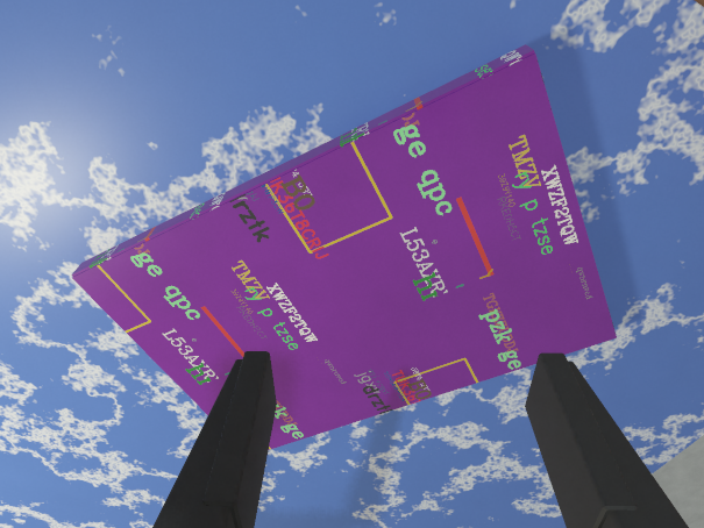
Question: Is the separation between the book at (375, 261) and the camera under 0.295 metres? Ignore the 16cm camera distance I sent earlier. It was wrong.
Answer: yes

